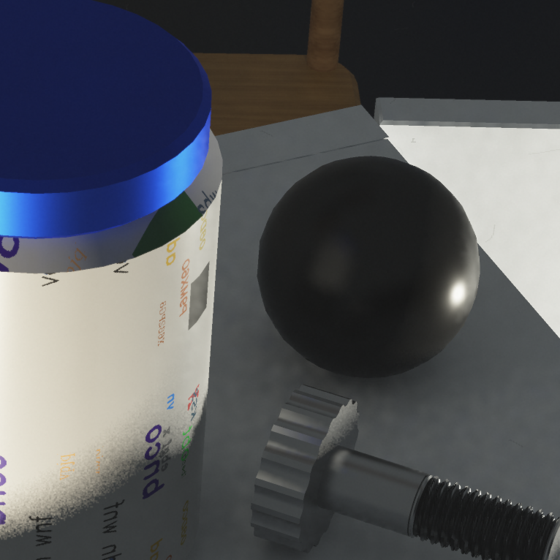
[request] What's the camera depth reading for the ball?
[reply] 720mm from the camera.
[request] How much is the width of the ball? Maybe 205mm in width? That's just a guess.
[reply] 56mm or so.
